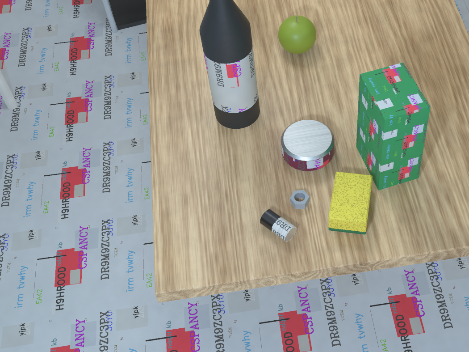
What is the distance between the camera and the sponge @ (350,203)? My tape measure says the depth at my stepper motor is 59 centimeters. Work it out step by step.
Actual span ≈ 9.2 cm
Opposite edges: (346, 232), (353, 173)
Span in the image = sqrt((353 - 346)^2 + (232 - 173)^2) = 59 px
Focal length ≈ 720 px
Distance from the camera = focal length * actual span / span in the image = 720 * 9.2 / 59 = 112.3 cm
